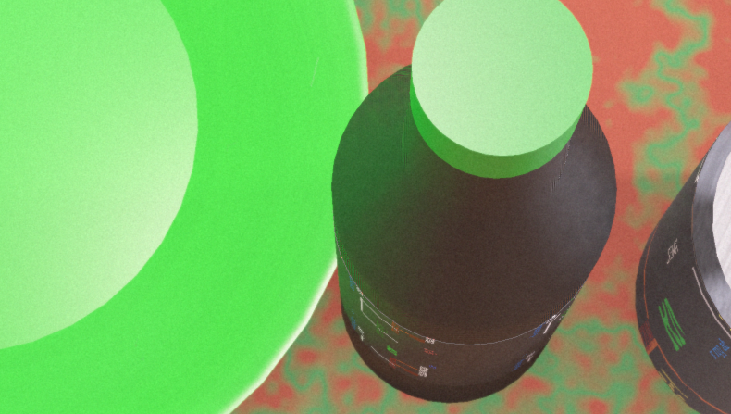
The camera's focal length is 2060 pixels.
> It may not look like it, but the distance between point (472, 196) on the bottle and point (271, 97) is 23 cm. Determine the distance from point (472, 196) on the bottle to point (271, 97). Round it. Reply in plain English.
23 cm, as you mentioned.
